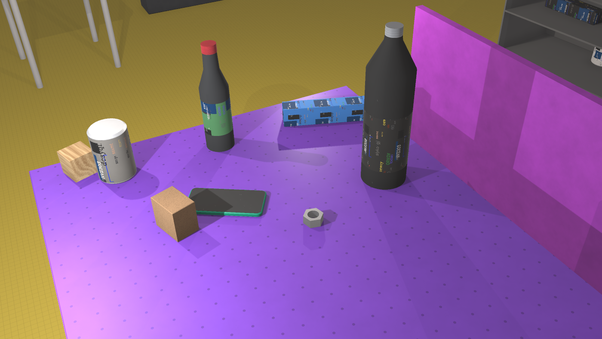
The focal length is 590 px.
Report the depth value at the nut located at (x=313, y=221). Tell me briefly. Roughly 40.5 in.
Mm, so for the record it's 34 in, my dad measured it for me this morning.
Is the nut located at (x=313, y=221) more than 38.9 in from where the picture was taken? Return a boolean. False
